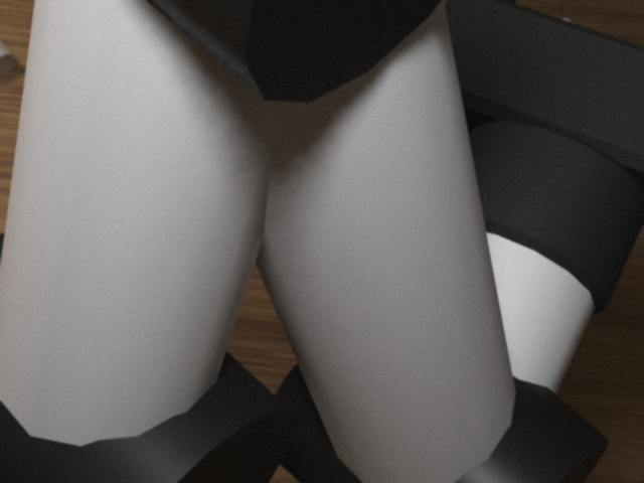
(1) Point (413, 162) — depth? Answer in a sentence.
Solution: The depth is 0.35 m.
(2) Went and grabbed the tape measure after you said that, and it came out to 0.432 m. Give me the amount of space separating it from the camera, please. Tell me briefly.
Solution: 0.432 m.
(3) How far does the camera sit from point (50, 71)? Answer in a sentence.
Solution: That's 0.397 m.
